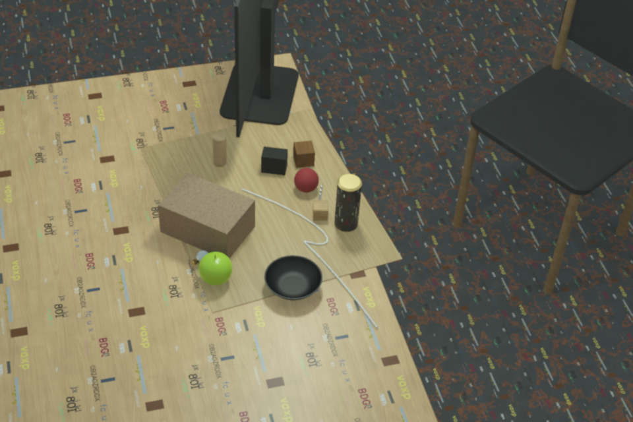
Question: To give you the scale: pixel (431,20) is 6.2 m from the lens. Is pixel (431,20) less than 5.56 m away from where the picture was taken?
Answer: Nope.

